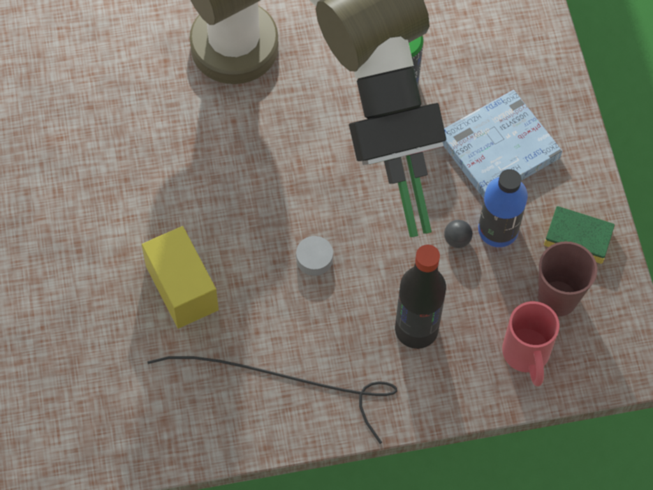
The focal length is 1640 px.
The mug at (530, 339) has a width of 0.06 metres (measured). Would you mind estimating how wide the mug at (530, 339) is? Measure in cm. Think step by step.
Real size ≈ 6.0 cm (as stated)
Answer: 6.0 cm
